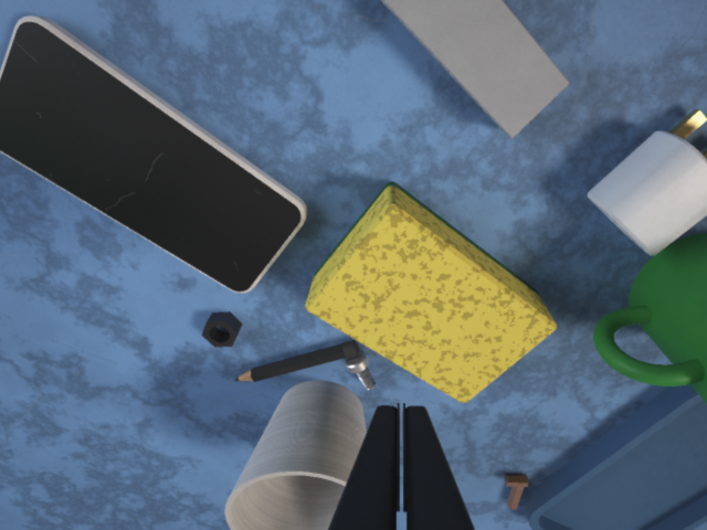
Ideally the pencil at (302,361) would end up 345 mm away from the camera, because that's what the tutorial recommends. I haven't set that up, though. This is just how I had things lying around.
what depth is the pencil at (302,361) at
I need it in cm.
27
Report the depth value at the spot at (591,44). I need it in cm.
17.9
